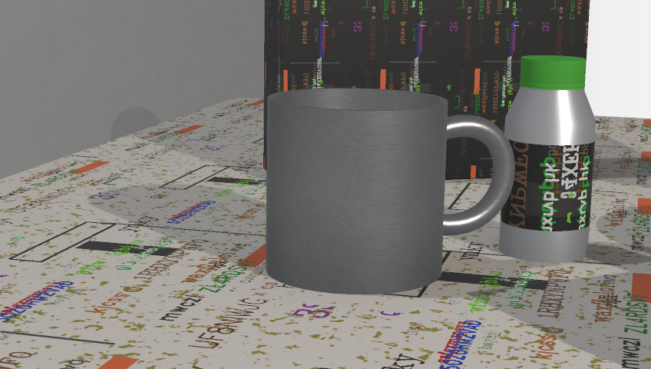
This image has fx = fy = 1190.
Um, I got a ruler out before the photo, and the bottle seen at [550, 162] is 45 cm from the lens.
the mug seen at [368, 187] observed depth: 40 cm
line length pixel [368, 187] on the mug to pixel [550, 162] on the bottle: 8 cm
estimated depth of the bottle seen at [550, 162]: 45 cm
